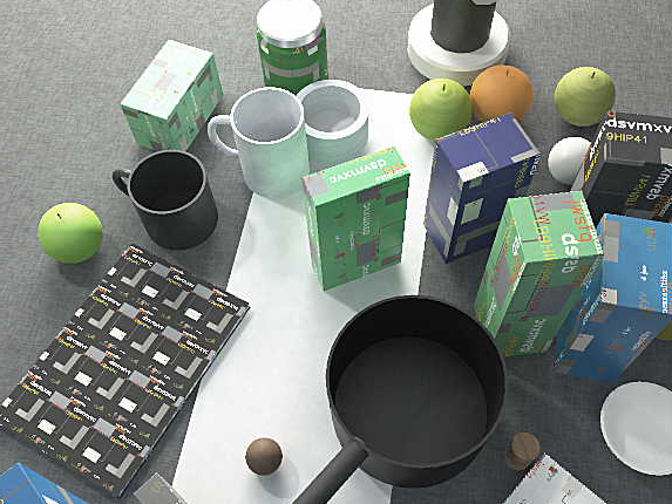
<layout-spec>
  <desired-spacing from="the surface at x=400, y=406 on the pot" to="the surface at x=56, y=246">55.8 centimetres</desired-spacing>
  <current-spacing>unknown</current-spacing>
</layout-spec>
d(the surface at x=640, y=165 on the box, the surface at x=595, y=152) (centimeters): 5.9
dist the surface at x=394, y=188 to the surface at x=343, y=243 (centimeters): 8.7
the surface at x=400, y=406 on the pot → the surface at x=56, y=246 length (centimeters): 41.8
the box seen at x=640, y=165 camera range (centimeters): 70
